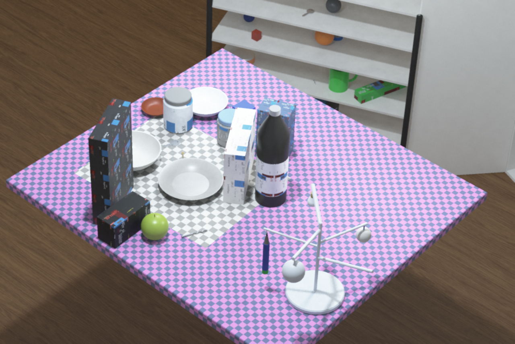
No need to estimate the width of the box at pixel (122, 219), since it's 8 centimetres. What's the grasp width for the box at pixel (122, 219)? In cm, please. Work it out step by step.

Physical size ≈ 8.0 cm (your figure)
Answer: 8.0 cm
